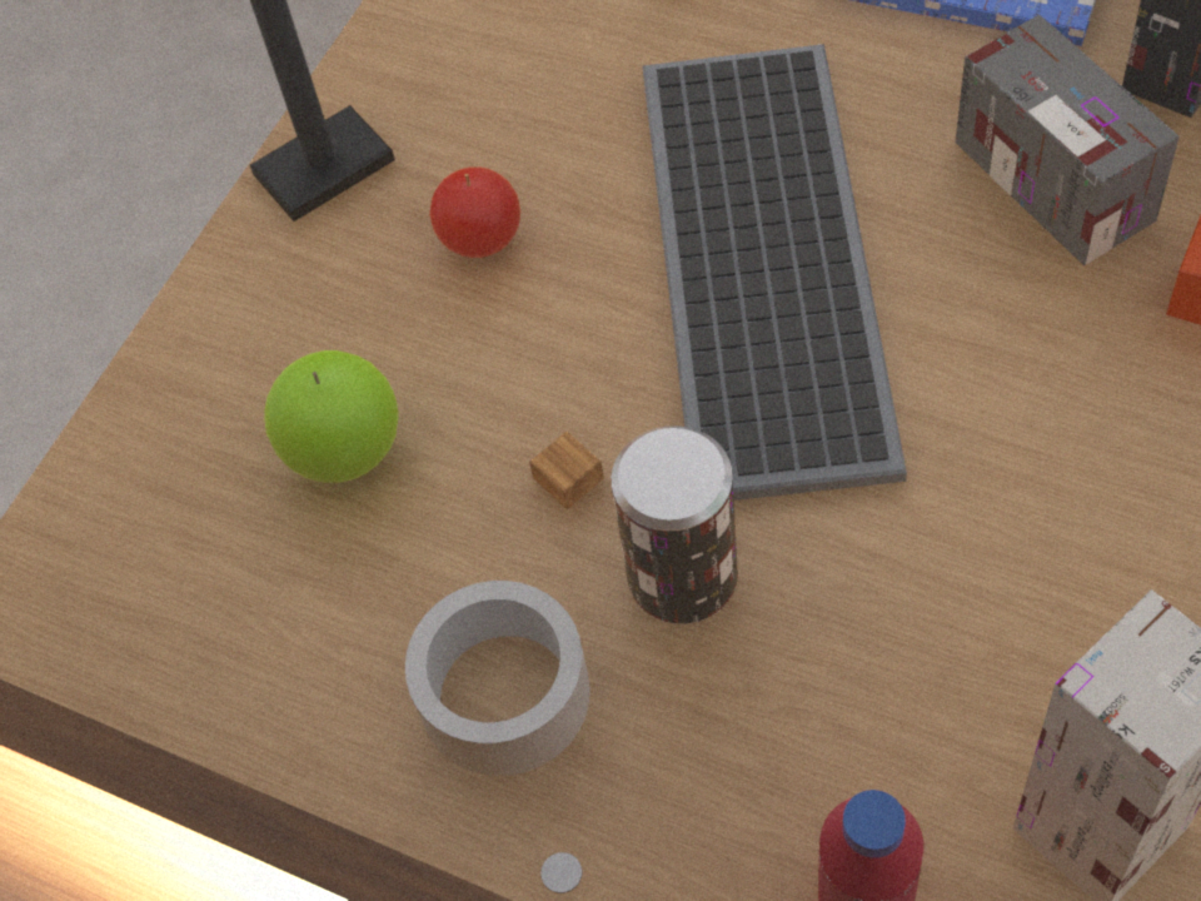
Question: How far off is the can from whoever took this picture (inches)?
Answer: 38.1 inches

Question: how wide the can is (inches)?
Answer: 2.5 inches

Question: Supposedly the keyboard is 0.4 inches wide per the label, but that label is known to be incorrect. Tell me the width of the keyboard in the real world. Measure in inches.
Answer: 5.1 inches

